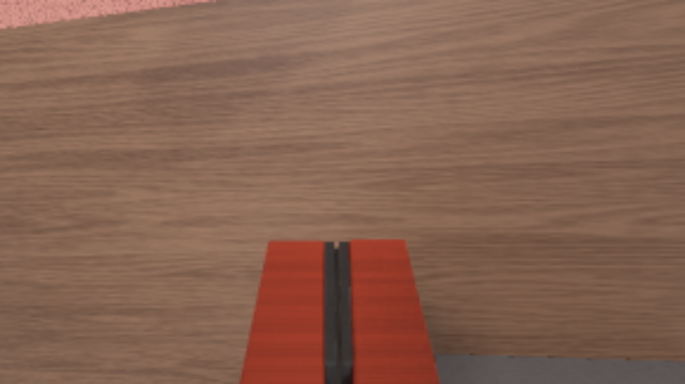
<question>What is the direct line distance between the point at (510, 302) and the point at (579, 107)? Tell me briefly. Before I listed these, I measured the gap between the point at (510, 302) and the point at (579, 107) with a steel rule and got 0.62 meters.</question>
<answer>0.62 meters</answer>
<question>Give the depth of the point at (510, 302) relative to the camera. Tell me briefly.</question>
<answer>1.86 meters from the camera.</answer>
